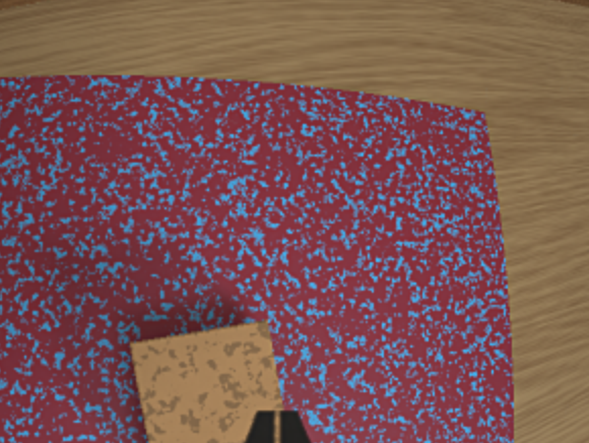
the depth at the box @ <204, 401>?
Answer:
195 millimetres
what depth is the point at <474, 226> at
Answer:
289 millimetres
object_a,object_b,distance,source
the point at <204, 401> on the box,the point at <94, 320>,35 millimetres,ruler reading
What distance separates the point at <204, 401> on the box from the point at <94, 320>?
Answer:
35 millimetres
